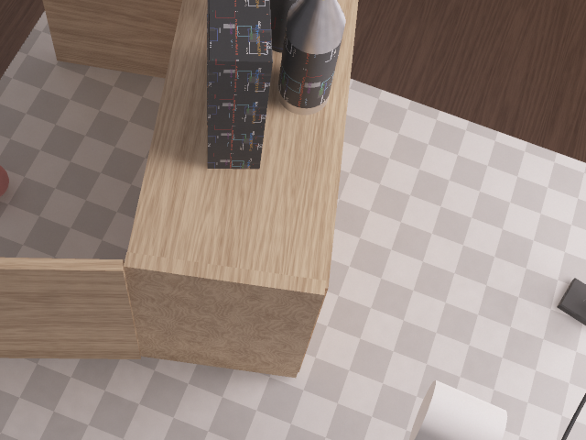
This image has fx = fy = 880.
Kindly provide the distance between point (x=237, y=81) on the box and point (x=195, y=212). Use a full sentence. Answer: The straight-line distance between point (x=237, y=81) on the box and point (x=195, y=212) is 8 inches.
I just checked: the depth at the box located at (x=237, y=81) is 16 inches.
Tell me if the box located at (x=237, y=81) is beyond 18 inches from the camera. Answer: no
